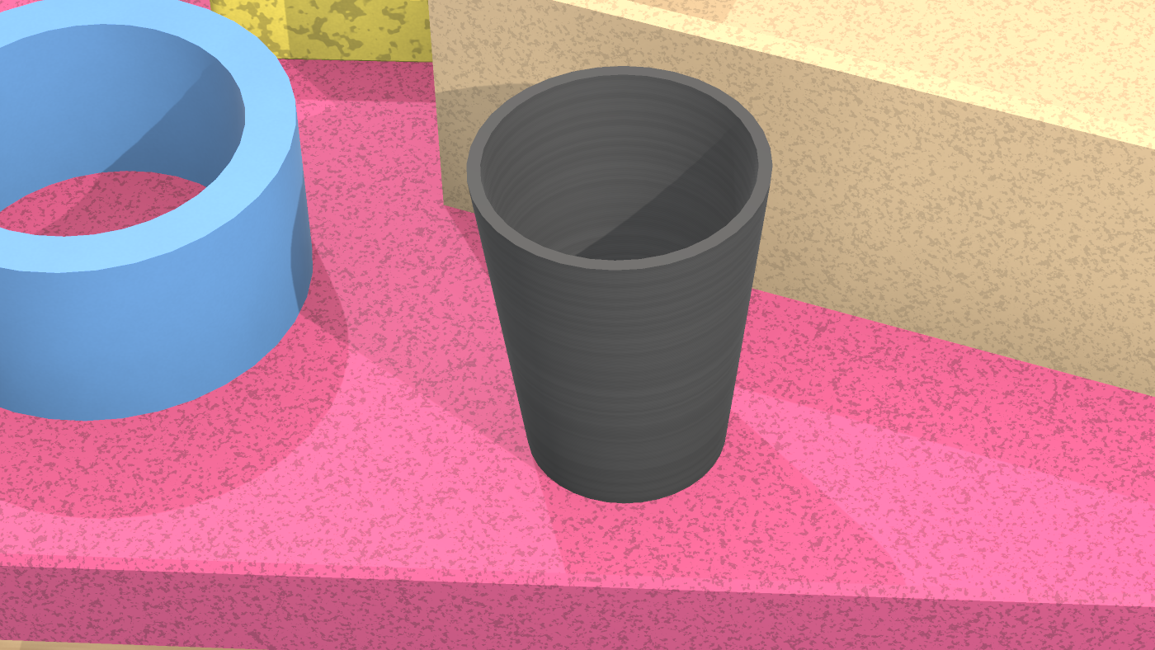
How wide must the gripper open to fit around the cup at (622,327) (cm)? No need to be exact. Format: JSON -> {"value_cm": 6}
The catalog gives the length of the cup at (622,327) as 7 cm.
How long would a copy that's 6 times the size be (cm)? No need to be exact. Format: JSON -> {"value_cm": 42}
